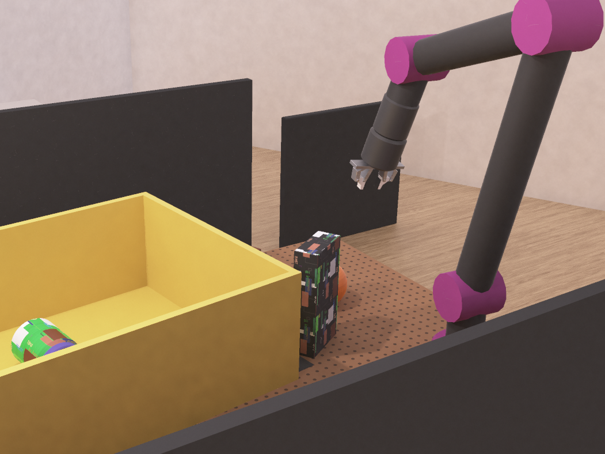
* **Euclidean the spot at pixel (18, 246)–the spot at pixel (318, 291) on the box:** 46.4 cm
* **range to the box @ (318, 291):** 132.8 cm
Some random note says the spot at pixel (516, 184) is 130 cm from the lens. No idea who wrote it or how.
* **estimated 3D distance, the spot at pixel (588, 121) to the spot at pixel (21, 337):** 351.8 cm
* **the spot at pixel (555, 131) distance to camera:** 435.6 cm
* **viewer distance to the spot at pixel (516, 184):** 118.4 cm
